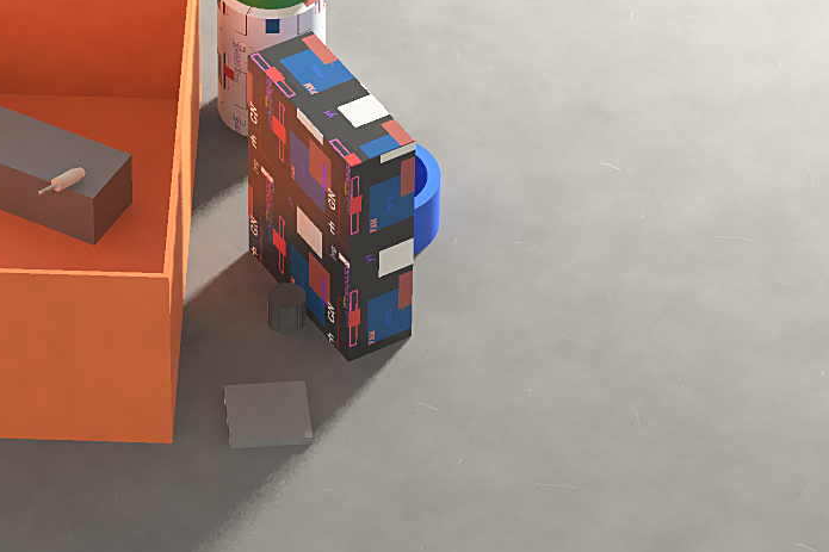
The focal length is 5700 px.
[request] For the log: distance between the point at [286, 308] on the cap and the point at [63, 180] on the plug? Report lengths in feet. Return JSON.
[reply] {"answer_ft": 0.7}
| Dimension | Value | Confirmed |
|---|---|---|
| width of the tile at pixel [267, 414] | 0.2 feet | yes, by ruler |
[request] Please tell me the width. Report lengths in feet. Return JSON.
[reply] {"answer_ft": 0.2}
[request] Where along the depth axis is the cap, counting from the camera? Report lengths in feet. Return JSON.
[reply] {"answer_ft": 14.2}
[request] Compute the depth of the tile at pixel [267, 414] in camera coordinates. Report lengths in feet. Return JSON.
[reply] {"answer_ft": 14.1}
